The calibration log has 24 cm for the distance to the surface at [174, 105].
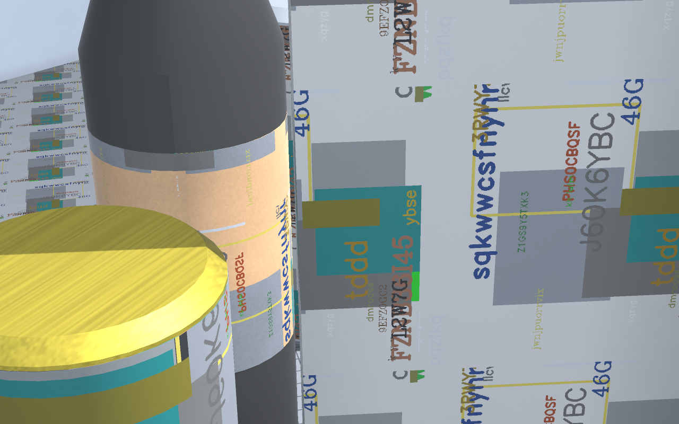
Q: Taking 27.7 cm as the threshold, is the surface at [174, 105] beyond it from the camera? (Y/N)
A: N
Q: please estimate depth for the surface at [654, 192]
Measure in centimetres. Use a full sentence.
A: The distance between the lens and the surface at [654, 192] is 20.7 cm.
